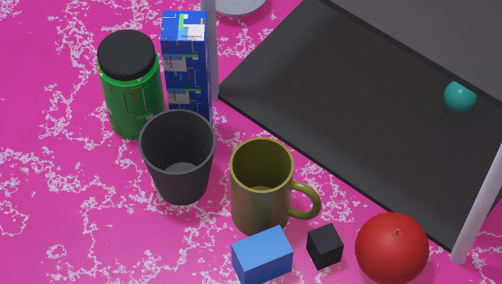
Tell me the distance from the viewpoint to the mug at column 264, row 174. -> 1.042 meters from the camera.
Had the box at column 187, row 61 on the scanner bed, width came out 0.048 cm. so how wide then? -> I think there's been a mix-up: it looks like 0.048 meters, not 0.048 cm.
